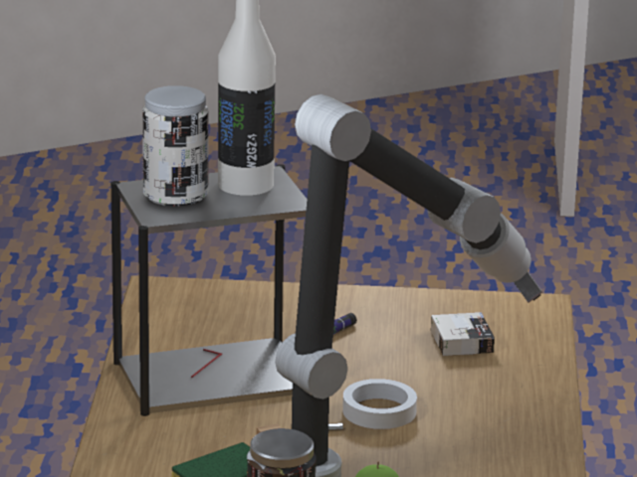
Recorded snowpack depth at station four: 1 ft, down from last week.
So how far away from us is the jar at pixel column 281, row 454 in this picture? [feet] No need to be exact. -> 10 ft
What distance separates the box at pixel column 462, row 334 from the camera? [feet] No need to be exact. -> 11 ft
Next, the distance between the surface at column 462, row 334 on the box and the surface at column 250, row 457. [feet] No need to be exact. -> 2 ft
